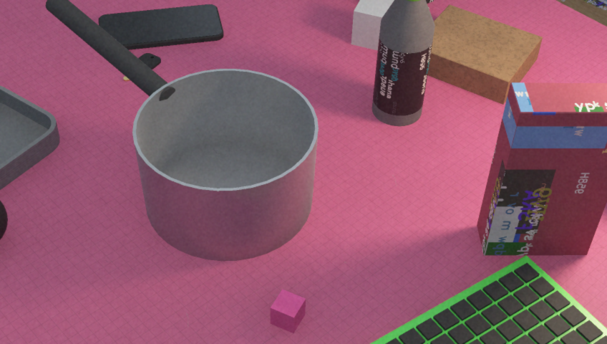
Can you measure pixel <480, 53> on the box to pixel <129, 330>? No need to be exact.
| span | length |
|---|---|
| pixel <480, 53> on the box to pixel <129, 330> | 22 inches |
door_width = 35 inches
22 inches
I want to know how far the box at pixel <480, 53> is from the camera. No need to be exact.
44 inches
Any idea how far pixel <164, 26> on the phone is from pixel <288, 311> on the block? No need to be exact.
20 inches
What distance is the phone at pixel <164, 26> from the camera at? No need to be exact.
47 inches
